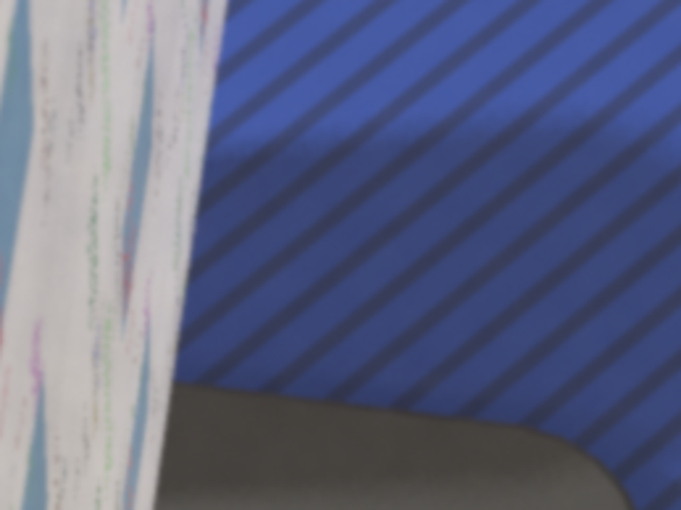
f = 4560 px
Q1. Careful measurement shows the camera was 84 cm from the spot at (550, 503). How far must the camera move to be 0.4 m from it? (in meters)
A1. 0.44 m

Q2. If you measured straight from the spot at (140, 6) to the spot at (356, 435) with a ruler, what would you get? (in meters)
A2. approximately 0.362 m

